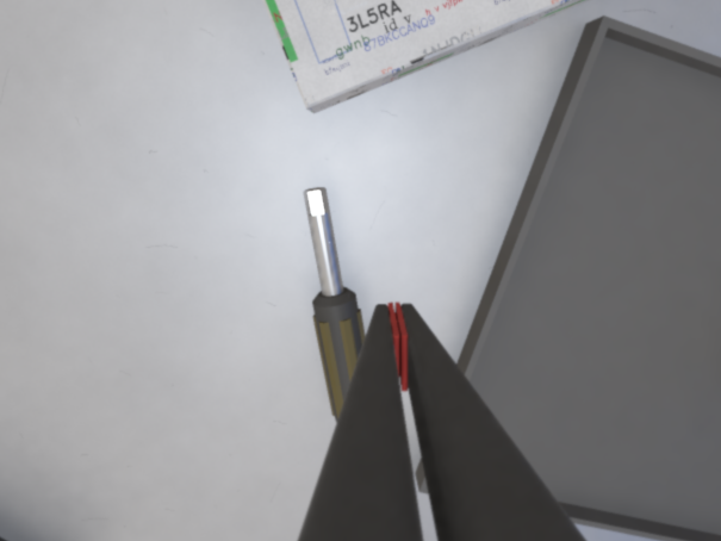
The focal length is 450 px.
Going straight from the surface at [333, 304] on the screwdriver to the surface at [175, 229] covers 3 inches.
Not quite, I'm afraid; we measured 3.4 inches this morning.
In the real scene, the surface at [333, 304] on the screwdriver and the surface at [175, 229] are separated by 3.4 inches, point to point.
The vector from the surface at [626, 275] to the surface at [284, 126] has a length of 7.5 inches.
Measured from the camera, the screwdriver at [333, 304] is 8.5 inches away.
